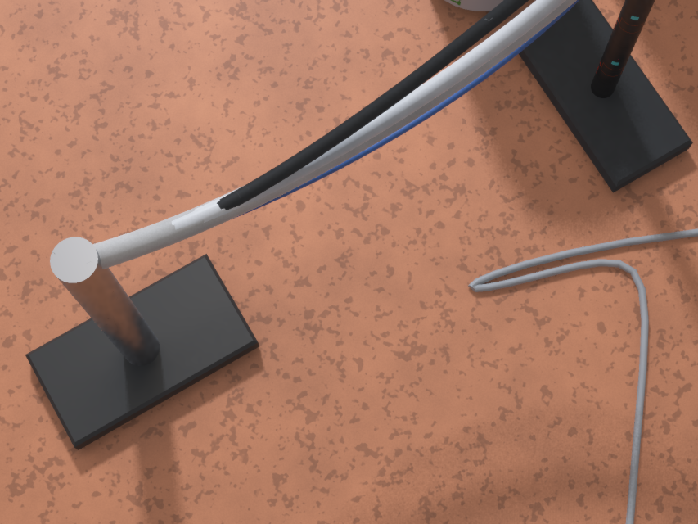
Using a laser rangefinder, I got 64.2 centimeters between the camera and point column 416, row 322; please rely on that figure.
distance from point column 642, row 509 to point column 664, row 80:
21.9 centimeters
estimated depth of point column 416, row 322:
64.2 centimeters
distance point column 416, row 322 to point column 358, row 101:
12 centimeters
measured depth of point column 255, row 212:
65.9 centimeters
